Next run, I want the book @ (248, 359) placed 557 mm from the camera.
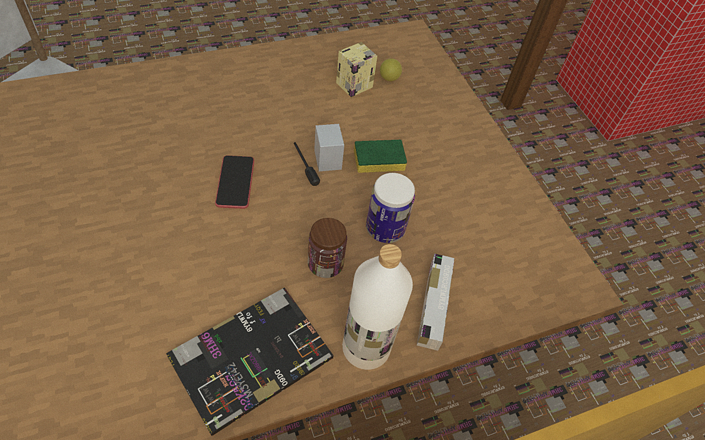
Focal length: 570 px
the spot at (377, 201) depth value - 1082 mm
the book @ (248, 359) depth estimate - 981 mm
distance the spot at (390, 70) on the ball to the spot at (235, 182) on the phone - 502 mm
